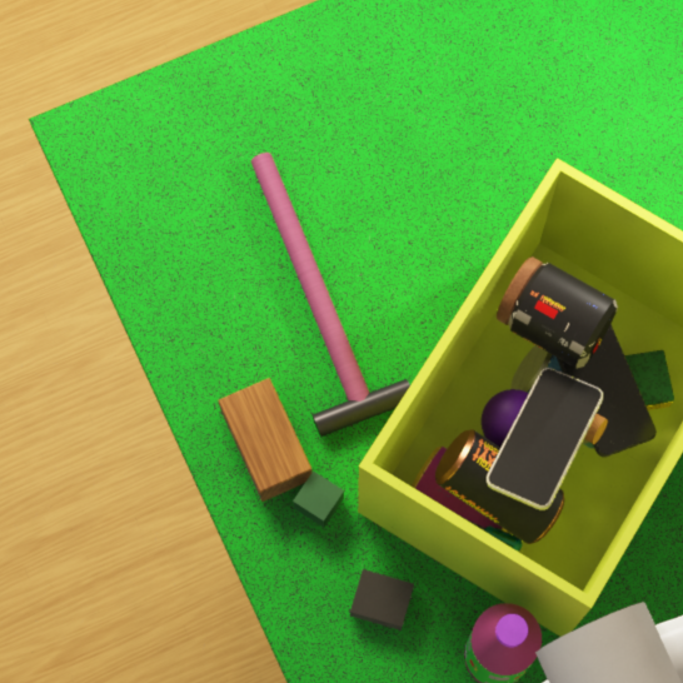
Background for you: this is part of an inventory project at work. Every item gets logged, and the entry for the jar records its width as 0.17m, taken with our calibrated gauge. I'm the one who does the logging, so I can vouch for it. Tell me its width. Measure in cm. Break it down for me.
Actual size = 17.0 cm (as stated)
Answer: 17.0 cm
